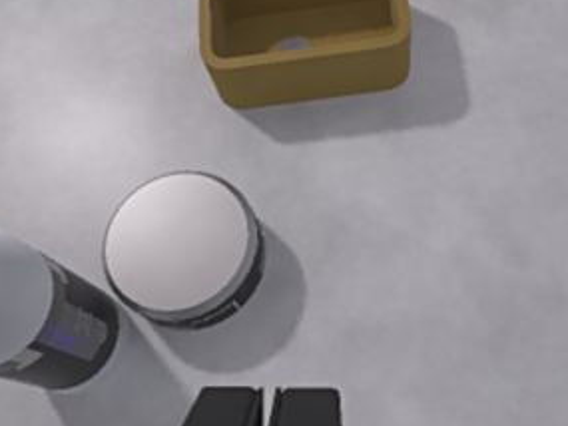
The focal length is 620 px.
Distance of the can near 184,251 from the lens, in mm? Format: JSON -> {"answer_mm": 332}
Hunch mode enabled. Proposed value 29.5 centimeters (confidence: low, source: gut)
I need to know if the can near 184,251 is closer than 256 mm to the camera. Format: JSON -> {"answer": false}
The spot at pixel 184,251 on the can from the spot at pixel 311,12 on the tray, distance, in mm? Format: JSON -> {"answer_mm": 191}
